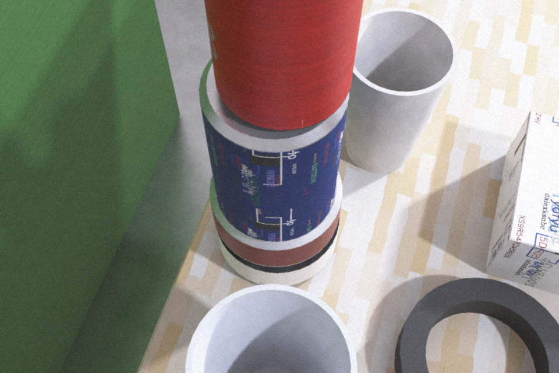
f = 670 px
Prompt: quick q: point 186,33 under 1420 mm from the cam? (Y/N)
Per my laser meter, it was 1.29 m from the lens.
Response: Y

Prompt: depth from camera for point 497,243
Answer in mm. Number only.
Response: 379

